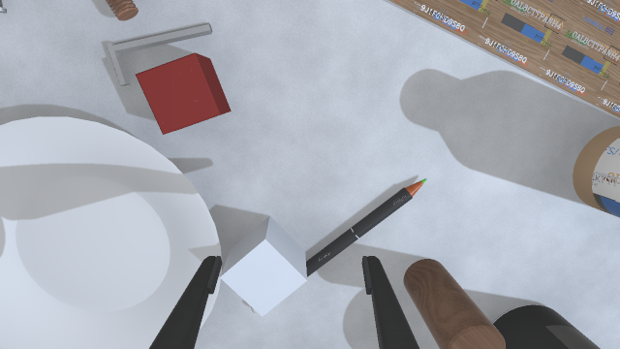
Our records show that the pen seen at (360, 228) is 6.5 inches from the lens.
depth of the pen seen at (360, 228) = 6.5 inches.
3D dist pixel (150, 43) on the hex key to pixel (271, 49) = 2.1 inches.
